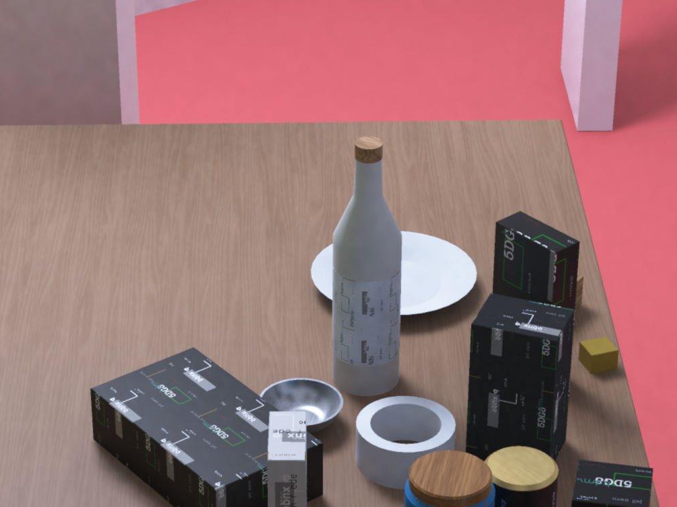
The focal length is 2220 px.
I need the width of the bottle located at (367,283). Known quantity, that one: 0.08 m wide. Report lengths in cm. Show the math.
Actual span = 8.0 cm (your figure)
There's nothing to calculate: the width is 8.0 cm.
